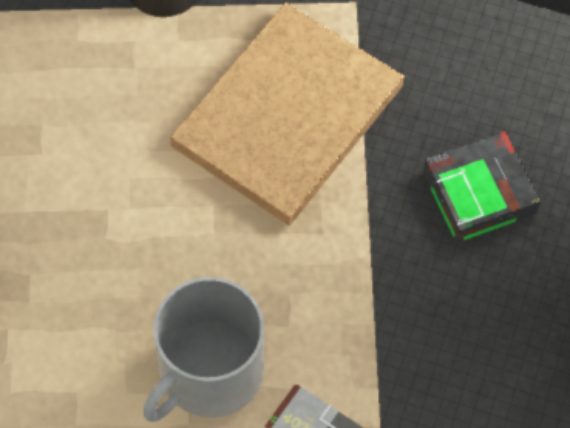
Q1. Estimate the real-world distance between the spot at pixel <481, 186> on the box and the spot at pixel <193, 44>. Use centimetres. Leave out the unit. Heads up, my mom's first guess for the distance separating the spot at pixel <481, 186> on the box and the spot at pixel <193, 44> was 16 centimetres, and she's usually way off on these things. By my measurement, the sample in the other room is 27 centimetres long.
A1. 31

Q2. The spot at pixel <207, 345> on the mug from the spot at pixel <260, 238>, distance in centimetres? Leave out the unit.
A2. 11

